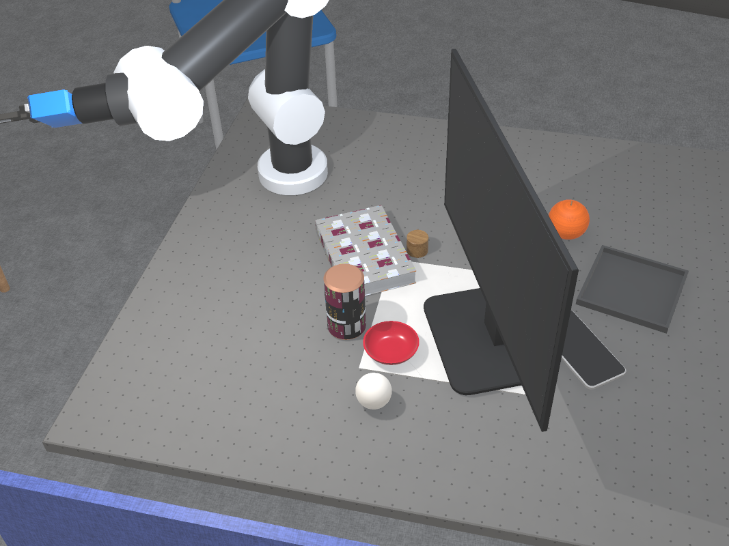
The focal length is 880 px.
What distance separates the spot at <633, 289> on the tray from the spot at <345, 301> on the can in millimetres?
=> ~523 mm
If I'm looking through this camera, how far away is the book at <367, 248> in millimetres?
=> ~1603 mm
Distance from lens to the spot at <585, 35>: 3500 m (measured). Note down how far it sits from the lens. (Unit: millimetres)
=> 3500 m can't be right. It looks like about 3509 mm.
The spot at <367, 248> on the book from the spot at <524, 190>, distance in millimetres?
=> ~510 mm
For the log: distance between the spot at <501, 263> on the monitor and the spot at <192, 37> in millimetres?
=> ~610 mm
